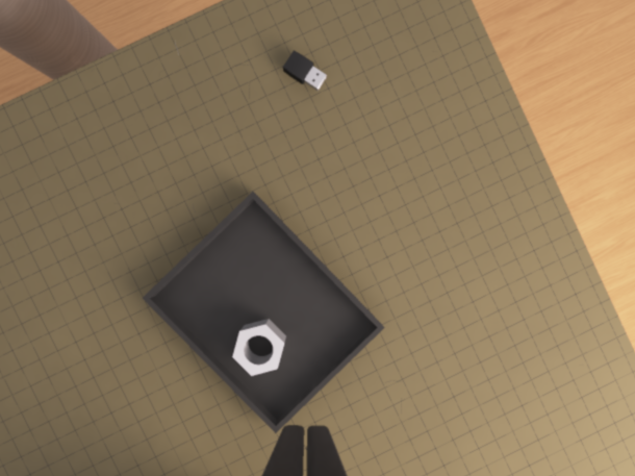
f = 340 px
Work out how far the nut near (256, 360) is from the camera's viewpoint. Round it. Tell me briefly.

Estimated at 10in.

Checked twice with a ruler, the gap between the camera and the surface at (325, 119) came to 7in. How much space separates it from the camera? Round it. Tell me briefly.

It's 7in, as stated.

